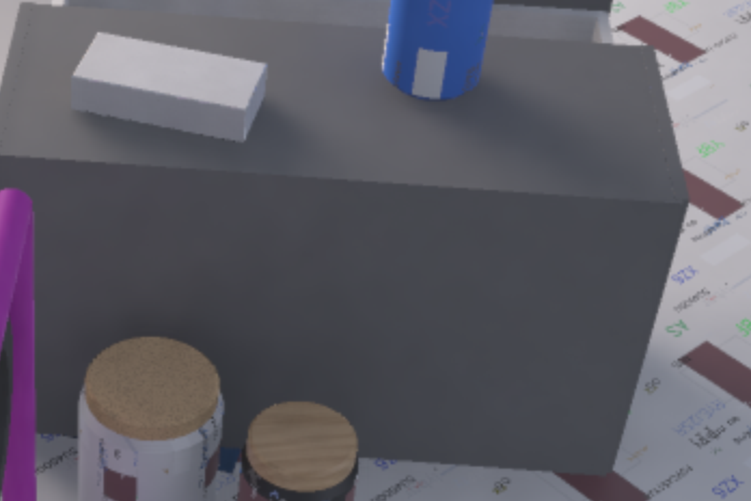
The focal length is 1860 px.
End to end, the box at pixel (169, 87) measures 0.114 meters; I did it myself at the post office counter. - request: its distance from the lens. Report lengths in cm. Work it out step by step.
Actual span ≈ 11.4 cm (given)
Edges: (75, 69), (260, 104)
Span in the image = √((260 − 75)² + (104 − 69)²) = 188 px
Depth = focal length × actual span ÷ span in the image = 1860 × 11.4 ÷ 188 = 112.8 cm
